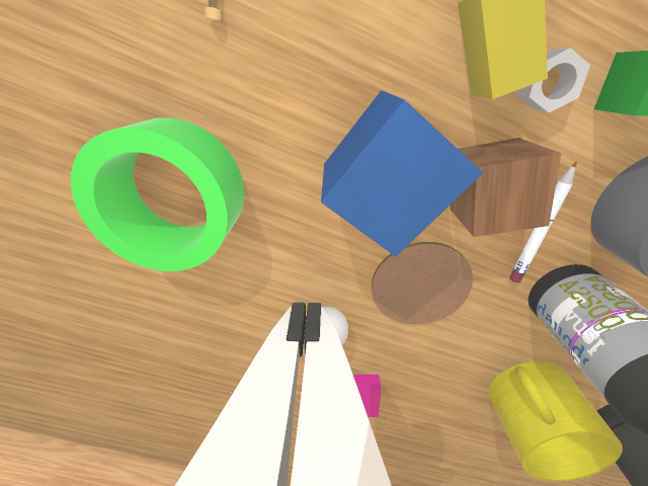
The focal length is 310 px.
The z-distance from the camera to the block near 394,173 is 16.4 cm.
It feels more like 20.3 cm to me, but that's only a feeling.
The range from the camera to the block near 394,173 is 16.4 cm.
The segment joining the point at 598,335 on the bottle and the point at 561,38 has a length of 20.7 cm.
